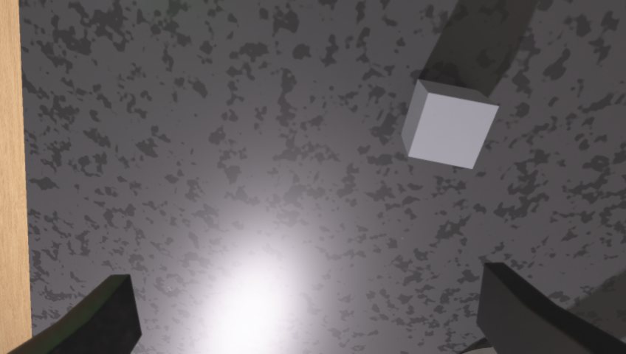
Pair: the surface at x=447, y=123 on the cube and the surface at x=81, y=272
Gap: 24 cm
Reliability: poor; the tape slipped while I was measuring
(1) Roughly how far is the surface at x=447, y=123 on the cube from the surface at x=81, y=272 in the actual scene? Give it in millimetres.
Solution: 291
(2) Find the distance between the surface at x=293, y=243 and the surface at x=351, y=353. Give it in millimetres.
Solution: 117
